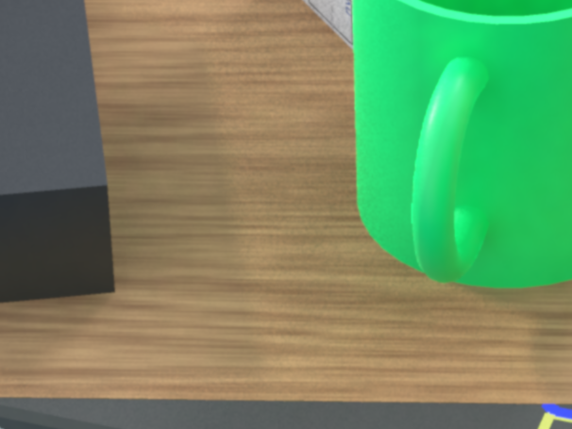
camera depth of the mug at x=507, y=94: 36 inches
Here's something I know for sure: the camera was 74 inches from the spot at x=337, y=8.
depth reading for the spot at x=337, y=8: 74 inches
